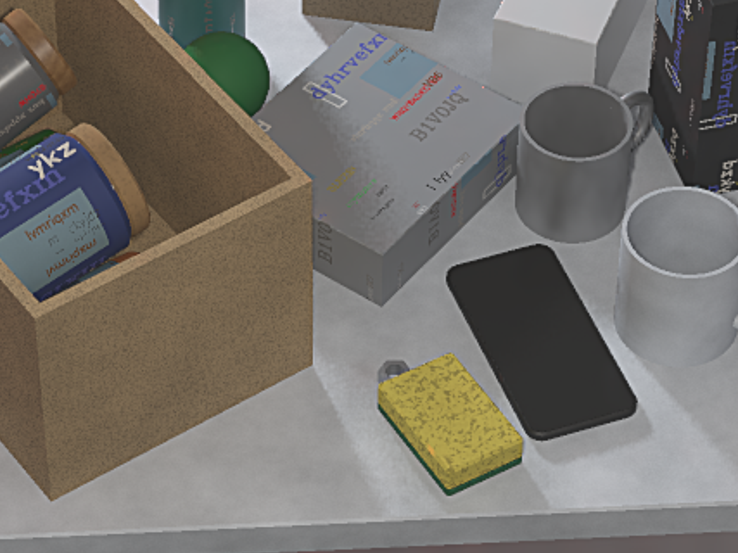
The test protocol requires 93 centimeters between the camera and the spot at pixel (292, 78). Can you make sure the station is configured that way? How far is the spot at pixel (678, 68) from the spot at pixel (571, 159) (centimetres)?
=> 11 centimeters
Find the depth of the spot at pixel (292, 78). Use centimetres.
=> 241 centimeters
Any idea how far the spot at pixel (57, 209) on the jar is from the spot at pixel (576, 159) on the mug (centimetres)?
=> 35 centimeters
